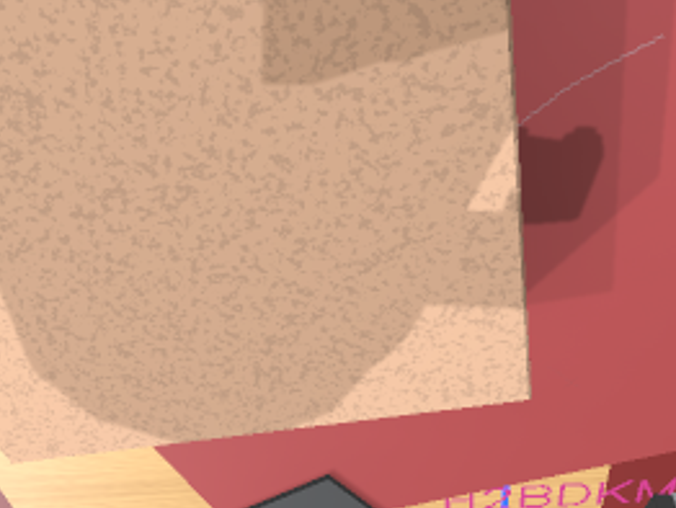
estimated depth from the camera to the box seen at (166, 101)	15 centimetres
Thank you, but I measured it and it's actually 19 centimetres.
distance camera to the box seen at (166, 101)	19 centimetres
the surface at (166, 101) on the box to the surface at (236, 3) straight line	2.8 centimetres
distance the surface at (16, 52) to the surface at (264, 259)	8 centimetres
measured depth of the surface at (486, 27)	18.3 centimetres
